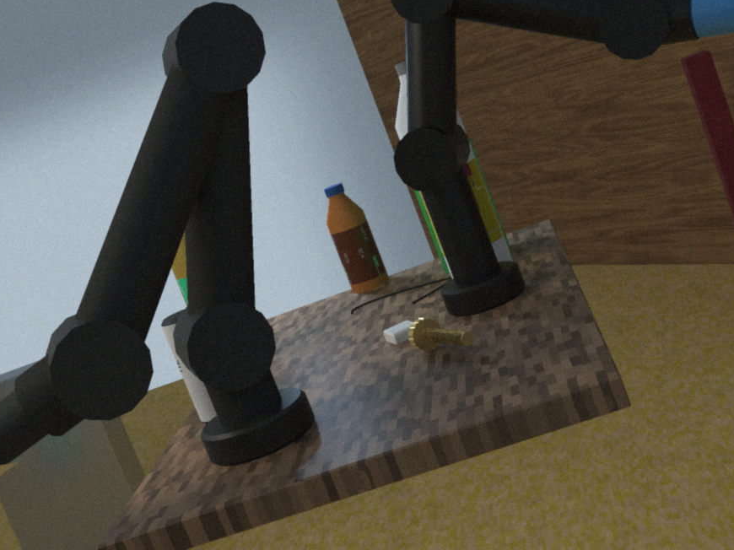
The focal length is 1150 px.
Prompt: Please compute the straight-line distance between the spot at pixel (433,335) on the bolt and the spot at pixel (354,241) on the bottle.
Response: 1.7 ft

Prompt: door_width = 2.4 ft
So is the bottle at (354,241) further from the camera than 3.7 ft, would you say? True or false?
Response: True

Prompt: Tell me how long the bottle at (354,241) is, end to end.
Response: 0.6 ft

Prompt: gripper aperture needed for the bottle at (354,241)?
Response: 0.2 ft

